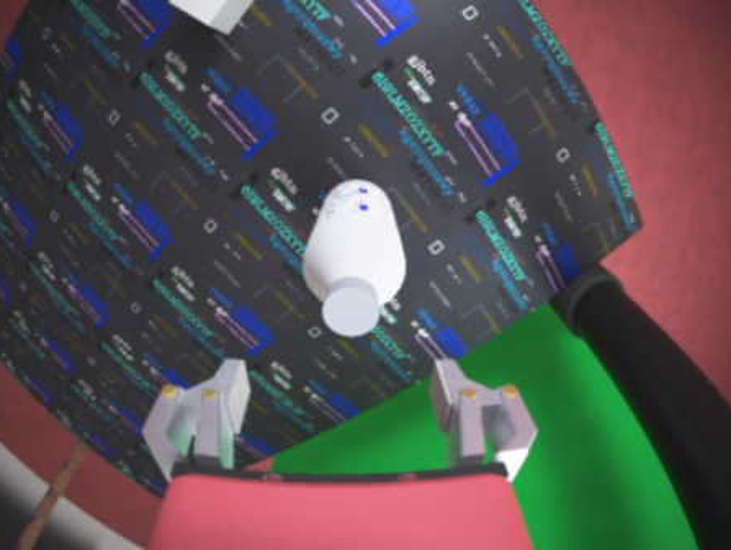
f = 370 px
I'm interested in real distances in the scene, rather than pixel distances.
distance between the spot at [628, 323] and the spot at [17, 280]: 81cm.
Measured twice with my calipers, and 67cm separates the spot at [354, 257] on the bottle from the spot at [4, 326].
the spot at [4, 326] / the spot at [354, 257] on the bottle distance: 67cm.
